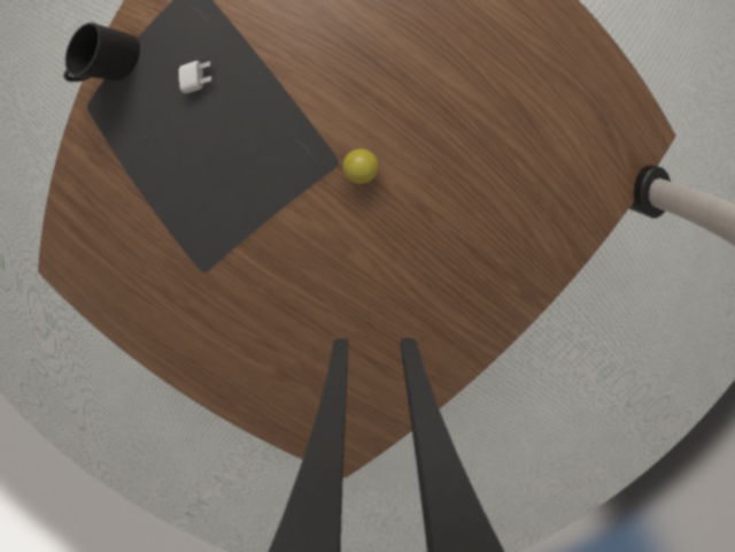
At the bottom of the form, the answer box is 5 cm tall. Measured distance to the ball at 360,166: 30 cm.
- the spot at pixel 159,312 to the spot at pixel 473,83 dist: 50 cm.
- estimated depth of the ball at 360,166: 30 cm.
